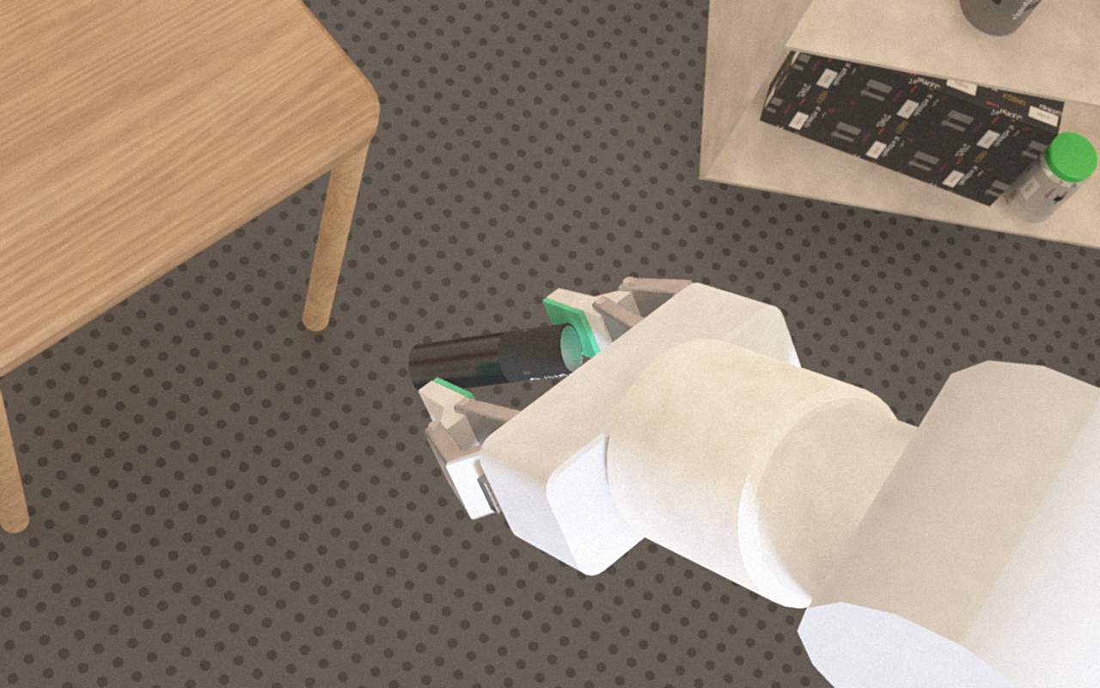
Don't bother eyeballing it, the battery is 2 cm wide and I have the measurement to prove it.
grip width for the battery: 2 cm
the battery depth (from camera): 72.1 cm
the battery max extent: 7.3 cm
